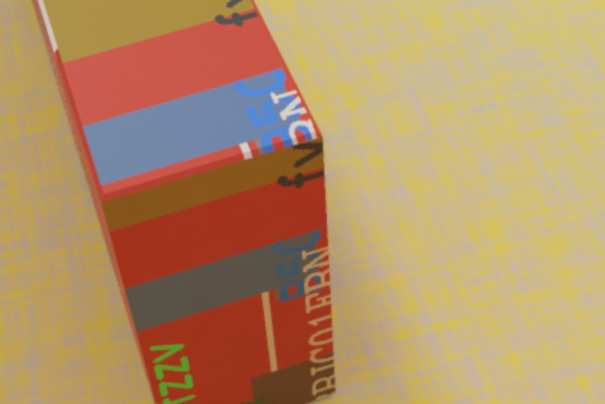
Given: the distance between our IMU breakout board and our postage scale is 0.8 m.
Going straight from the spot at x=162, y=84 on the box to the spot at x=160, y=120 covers 0.008 m.
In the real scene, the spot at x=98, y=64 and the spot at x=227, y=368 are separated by 0.067 m, point to point.
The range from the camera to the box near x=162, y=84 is 0.202 m.
